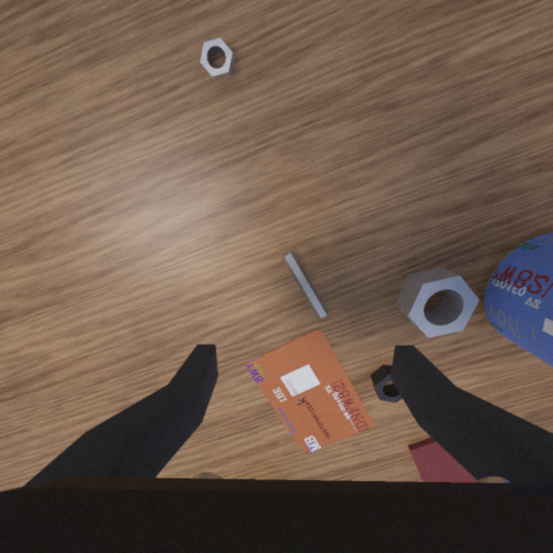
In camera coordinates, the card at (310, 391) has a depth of 17.7 centimeters.
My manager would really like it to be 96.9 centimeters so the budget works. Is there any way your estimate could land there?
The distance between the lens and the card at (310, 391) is 17.7 centimeters.
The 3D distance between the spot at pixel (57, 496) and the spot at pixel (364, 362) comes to 16.9 centimeters.
